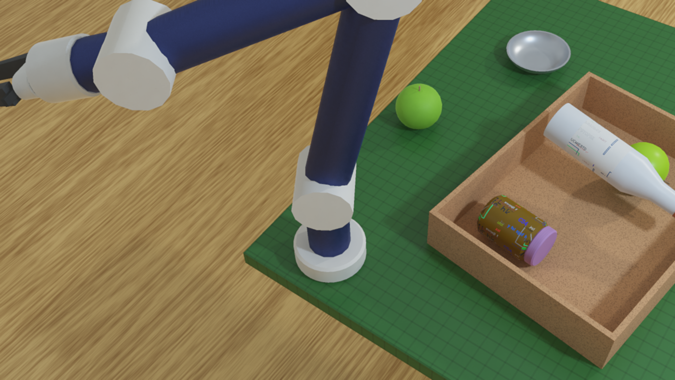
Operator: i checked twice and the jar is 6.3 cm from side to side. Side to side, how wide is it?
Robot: 6.3 cm.
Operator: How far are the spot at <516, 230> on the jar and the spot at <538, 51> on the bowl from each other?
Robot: 46.2 cm.
